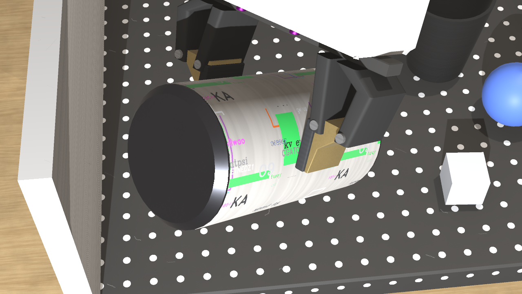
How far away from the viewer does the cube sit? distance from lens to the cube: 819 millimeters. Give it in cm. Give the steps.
Distance from the camera ~ 81.9 cm (given)
No estimate is needed, so the answer is 81.9 cm.
